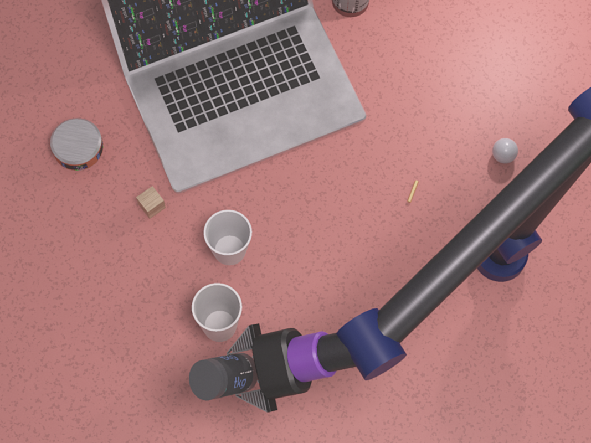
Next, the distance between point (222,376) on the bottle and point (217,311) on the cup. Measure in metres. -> 0.33 m.
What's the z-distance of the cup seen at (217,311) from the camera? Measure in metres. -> 2.02 m.
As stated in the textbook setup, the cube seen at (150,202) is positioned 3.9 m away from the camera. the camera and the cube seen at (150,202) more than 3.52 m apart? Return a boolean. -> True
